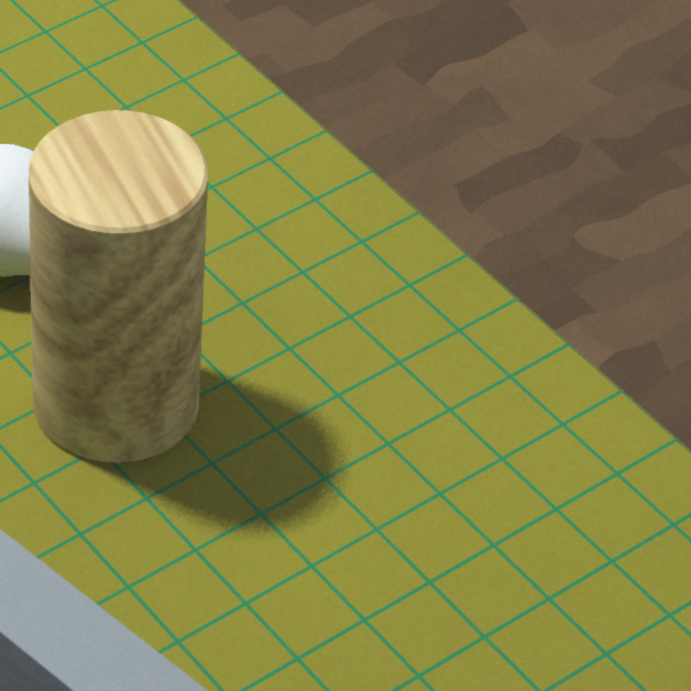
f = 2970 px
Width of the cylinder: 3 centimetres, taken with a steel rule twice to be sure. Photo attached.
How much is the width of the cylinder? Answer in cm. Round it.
3 centimetres
